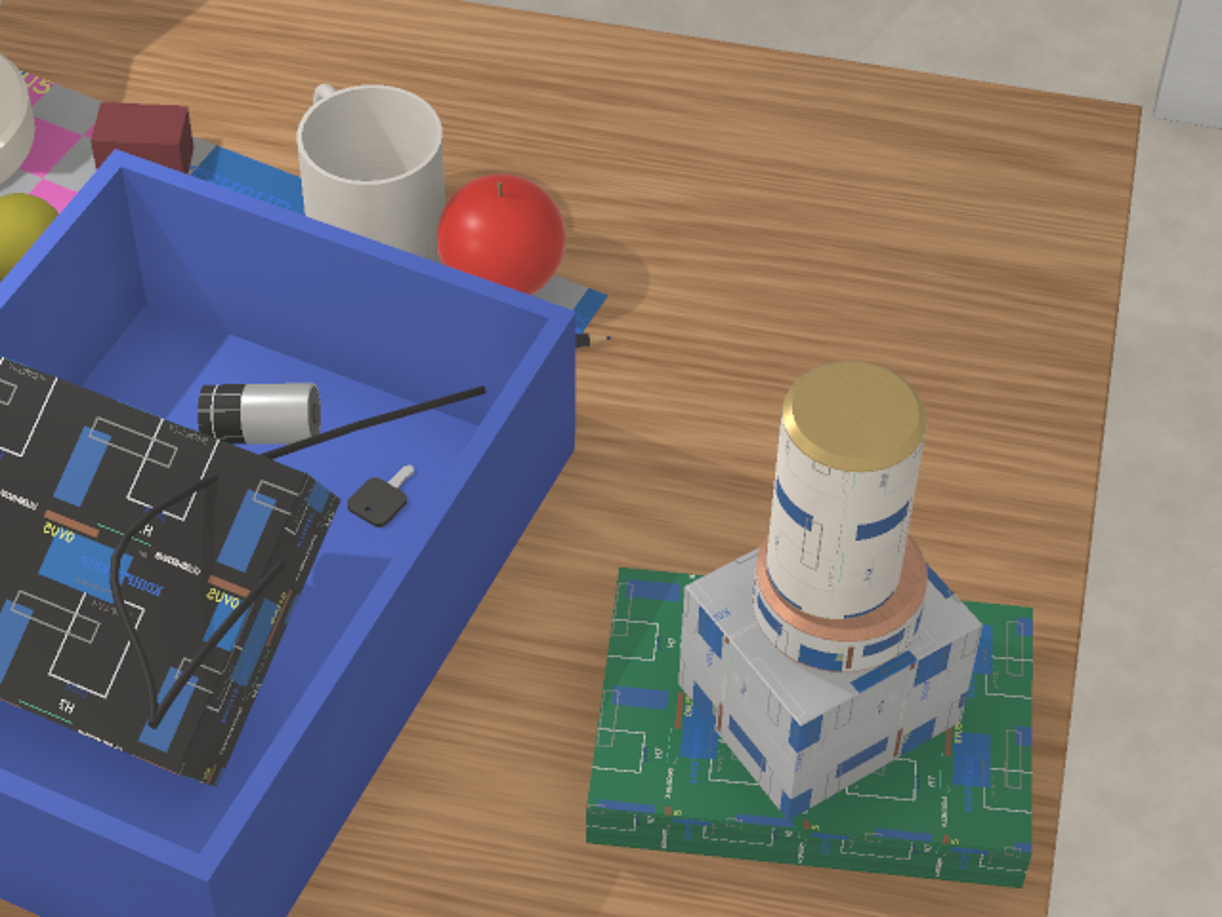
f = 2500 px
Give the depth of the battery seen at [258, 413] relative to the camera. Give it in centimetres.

Maybe 134.7 cm.

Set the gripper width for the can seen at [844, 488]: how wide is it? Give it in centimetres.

I'd say 6.4 cm.

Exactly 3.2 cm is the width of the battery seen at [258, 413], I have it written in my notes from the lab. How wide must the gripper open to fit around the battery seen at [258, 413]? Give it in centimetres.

3.2 cm wide.

